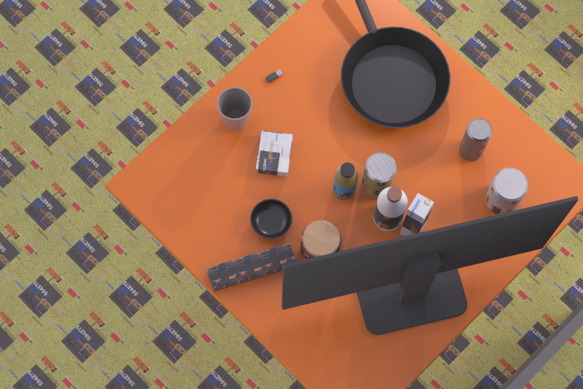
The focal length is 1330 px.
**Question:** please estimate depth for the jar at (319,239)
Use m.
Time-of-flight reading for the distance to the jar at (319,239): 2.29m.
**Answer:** 2.29m

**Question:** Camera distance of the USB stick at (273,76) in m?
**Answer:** approx. 2.46m

